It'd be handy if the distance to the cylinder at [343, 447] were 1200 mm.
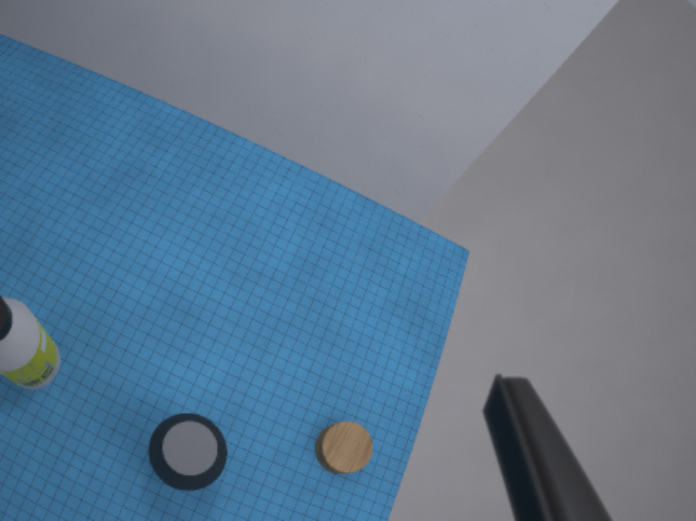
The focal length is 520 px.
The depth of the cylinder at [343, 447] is 398 mm.
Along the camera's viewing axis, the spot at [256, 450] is 399 mm out.
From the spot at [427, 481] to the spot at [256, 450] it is 947 mm.
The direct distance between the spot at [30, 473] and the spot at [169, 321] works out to 173 mm.
